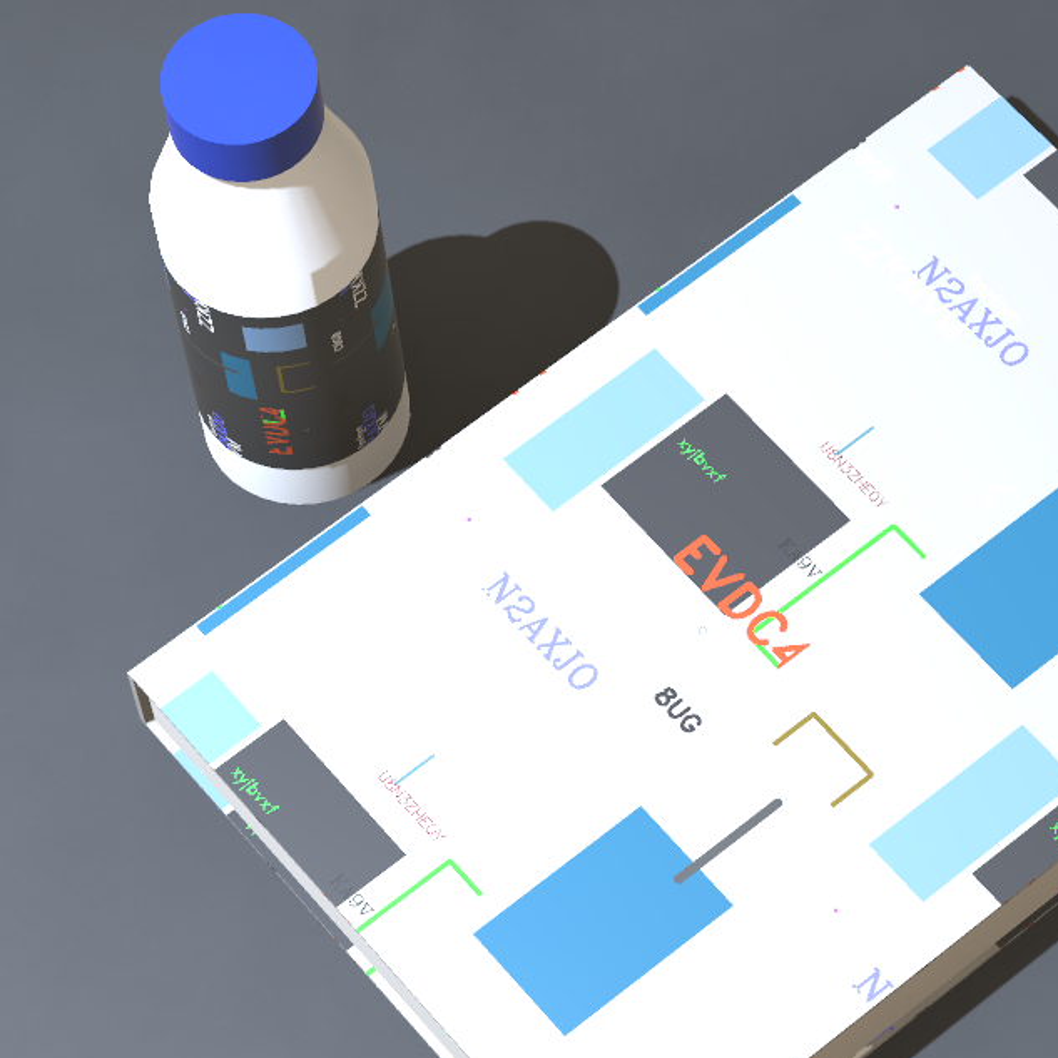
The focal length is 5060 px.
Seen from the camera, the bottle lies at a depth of 98.4 cm.
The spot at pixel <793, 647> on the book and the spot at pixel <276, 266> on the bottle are 13.1 cm apart.
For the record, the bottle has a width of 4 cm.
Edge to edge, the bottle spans 4 cm.
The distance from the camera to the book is 94.6 cm.
